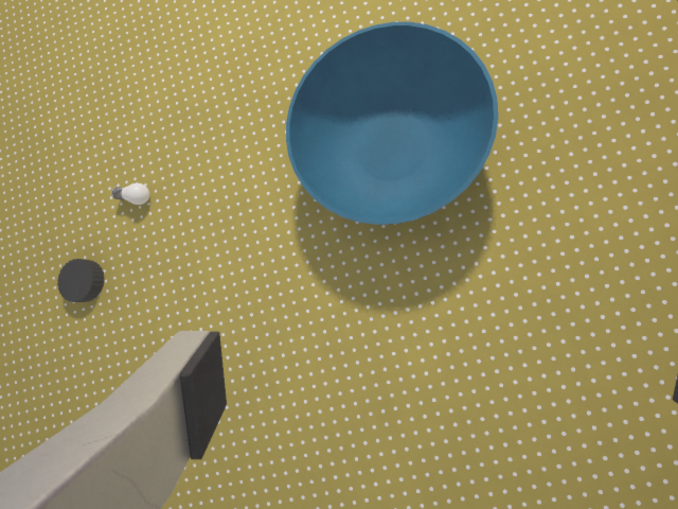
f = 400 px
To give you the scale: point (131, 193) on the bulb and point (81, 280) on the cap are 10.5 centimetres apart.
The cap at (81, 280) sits 40.6 centimetres from the camera.
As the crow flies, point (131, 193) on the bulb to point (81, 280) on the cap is 10.5 centimetres.
